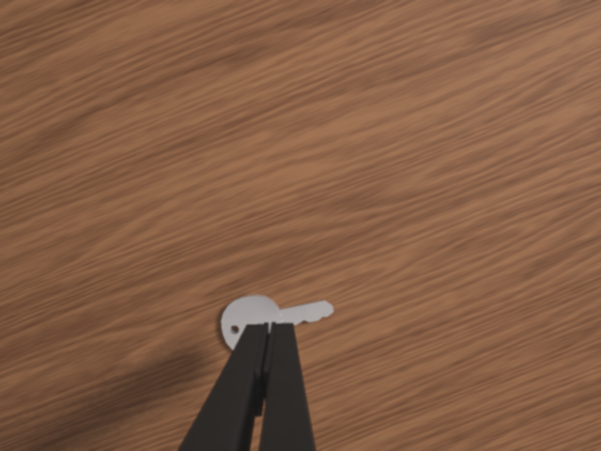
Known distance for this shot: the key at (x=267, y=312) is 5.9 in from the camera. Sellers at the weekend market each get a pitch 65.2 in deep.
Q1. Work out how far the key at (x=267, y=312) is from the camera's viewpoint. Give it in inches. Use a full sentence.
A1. The distance between the lens and the key at (x=267, y=312) is 5.9 in.

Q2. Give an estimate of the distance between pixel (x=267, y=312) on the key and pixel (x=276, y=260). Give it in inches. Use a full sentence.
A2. The segment joining pixel (x=267, y=312) on the key and pixel (x=276, y=260) has a length of 0.9 in.

